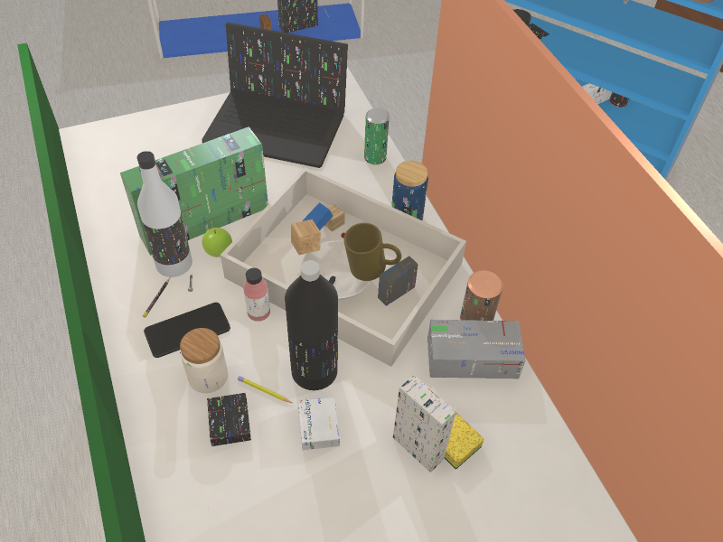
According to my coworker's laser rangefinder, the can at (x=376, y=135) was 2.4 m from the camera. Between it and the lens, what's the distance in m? 2.4 m.
